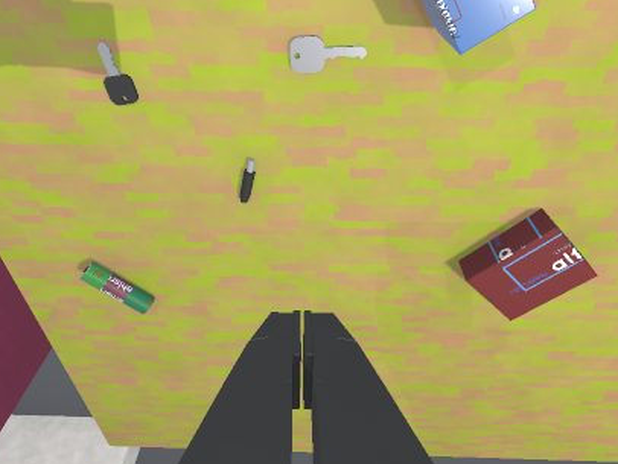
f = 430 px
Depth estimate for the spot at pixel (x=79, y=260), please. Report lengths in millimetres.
Roughly 419 mm from the viewpoint.

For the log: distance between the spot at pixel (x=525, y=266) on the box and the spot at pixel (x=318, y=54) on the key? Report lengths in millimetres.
Close to 249 mm.

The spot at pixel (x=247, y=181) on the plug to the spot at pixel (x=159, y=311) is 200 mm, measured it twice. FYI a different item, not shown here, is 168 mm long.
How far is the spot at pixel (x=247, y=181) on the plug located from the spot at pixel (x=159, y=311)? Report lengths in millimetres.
Straight line: 200 mm.

